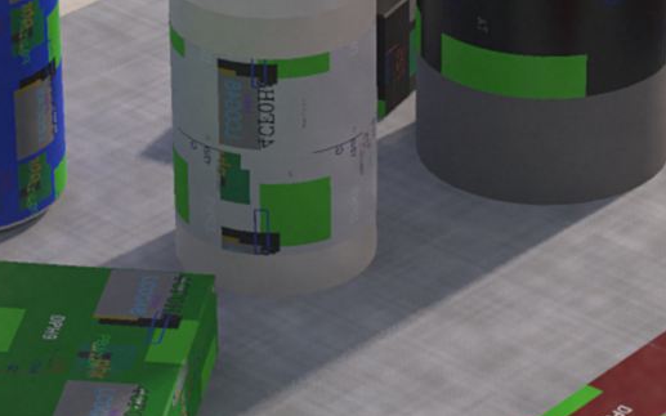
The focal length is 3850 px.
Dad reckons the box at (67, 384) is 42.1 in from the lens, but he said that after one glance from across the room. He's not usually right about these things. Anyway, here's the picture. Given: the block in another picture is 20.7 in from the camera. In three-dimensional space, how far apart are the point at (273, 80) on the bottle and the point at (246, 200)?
That's roughly 1.7 in.

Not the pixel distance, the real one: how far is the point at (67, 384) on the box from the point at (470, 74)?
Straight line: 8.3 in.

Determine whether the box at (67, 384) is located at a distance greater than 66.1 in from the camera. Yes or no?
No

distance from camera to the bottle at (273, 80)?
About 47.2 in from the camera.

